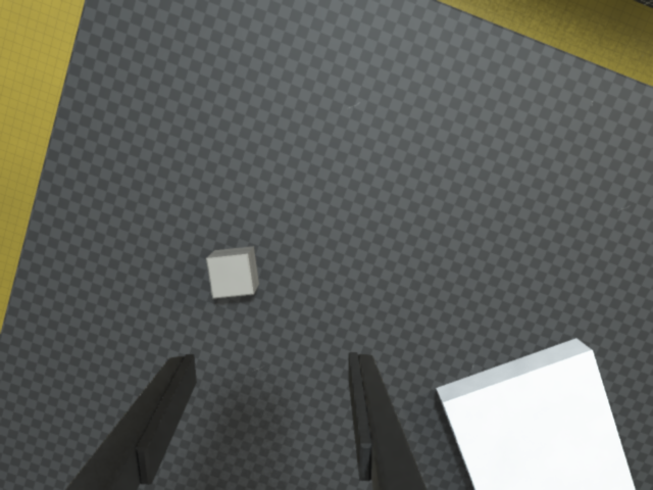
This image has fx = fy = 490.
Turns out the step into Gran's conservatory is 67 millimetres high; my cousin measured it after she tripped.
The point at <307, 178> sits 375 millimetres from the camera.
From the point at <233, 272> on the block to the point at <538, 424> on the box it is 263 millimetres.
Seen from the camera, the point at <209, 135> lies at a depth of 369 millimetres.
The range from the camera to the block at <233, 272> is 358 millimetres.
